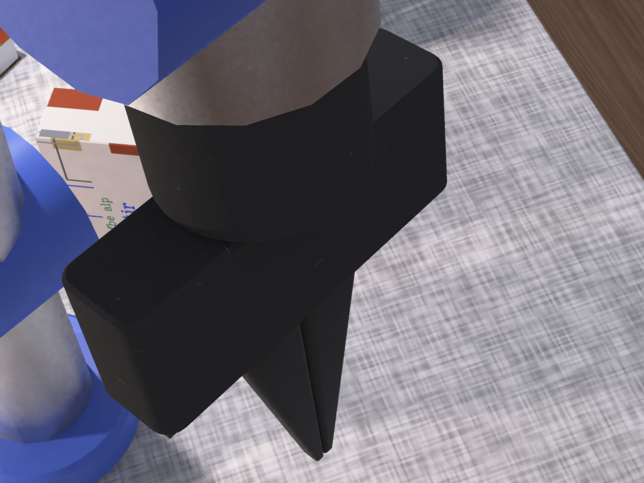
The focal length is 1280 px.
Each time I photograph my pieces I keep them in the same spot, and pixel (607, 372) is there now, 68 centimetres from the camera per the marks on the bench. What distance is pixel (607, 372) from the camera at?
According to the information above, 68 centimetres.
